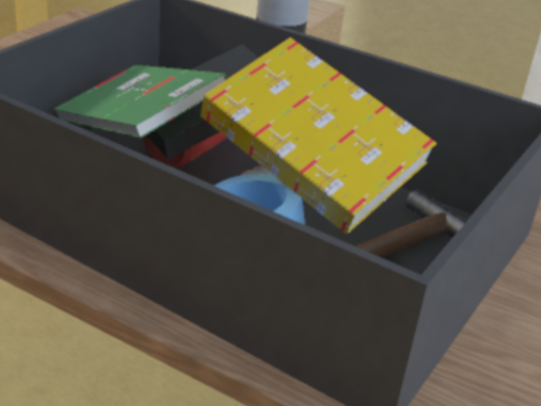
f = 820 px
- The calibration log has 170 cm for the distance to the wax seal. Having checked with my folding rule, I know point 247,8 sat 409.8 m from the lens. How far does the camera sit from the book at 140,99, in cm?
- 96.4 cm.
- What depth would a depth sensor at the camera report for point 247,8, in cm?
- About 409.8 cm, going by the photo. Is 409.8 m a typo?
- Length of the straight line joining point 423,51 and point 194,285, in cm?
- 316.9 cm.
